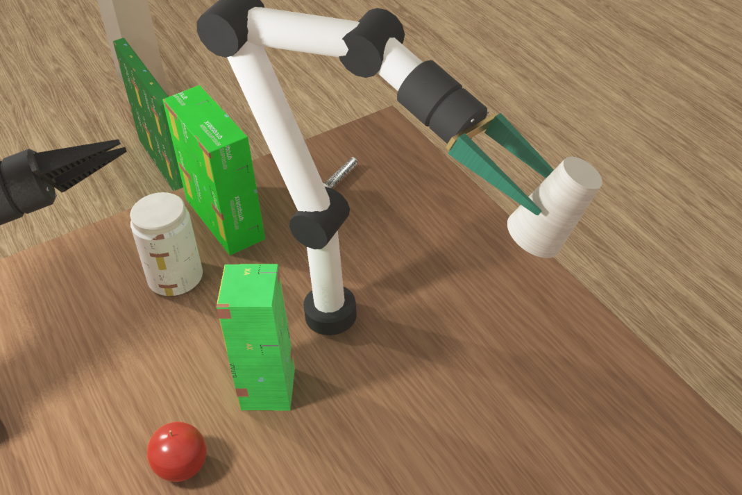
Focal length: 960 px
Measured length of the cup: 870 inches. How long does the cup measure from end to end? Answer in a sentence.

870 inches can't be right. It looks like about 4.6 inches.

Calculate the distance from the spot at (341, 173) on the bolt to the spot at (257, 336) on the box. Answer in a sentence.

I get 19.6 inches.

